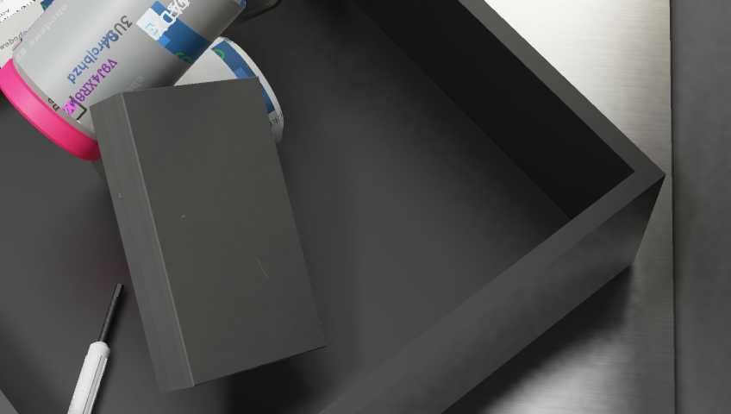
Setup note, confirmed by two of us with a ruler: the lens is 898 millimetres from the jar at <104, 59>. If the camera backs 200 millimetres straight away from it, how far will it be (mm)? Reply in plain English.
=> That comes to 1098 millimetres.
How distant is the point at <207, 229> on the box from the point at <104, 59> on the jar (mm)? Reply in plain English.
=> 122 millimetres
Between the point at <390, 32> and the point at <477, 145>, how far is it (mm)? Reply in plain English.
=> Straight line: 115 millimetres.
